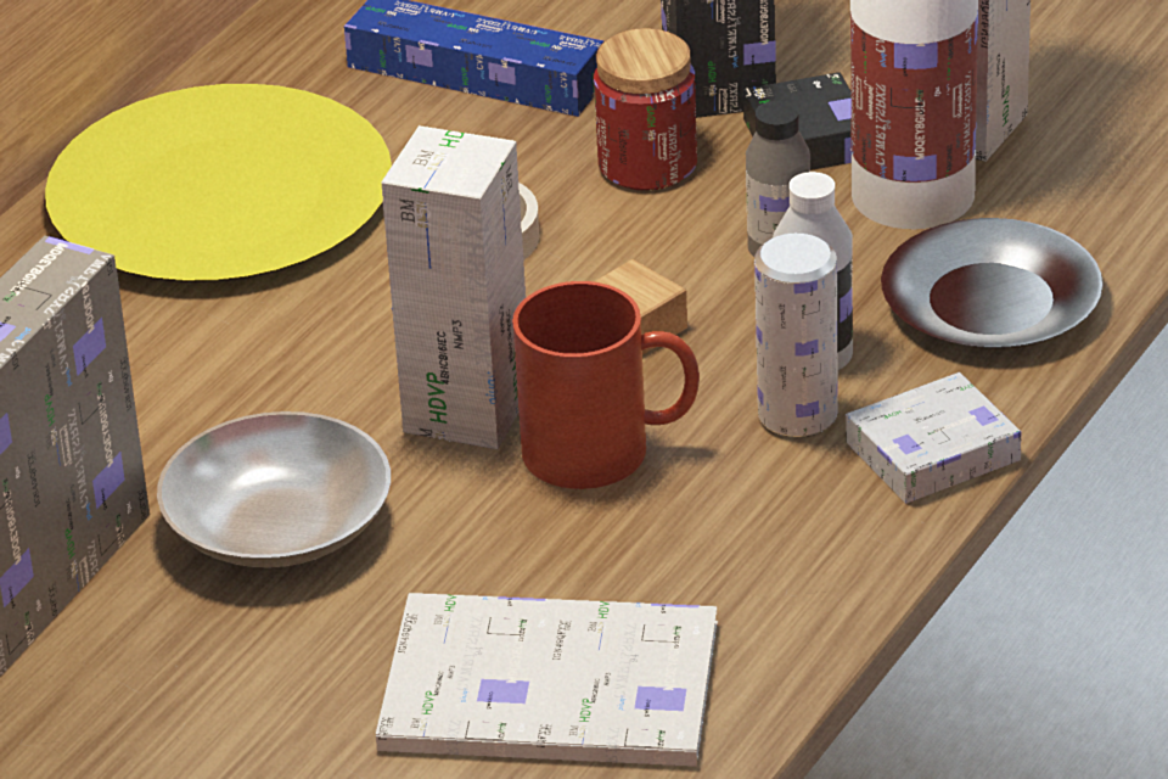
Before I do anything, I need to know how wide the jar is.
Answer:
0.07 metres.
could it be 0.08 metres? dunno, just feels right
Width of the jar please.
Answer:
0.07 metres.
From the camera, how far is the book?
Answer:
2.55 metres.
